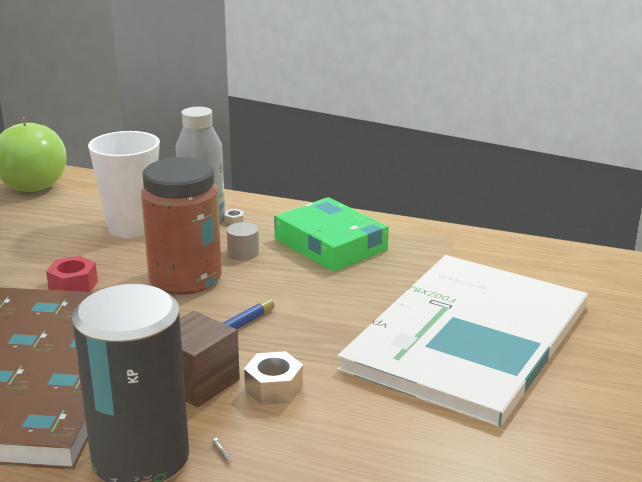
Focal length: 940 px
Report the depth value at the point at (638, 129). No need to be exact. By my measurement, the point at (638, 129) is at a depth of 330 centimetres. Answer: 330 centimetres
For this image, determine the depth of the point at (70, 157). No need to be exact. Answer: Approx. 213 centimetres
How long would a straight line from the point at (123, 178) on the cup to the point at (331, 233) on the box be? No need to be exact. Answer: Approx. 21 centimetres
